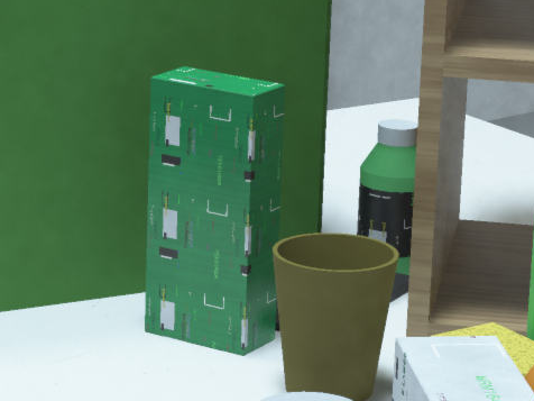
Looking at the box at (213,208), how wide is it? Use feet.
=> ~0.3 ft.
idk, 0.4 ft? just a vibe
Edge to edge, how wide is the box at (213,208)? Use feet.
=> ~0.3 ft.
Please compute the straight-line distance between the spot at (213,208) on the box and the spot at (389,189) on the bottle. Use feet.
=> ~0.7 ft.
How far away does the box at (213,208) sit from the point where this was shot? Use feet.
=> ~5 ft.
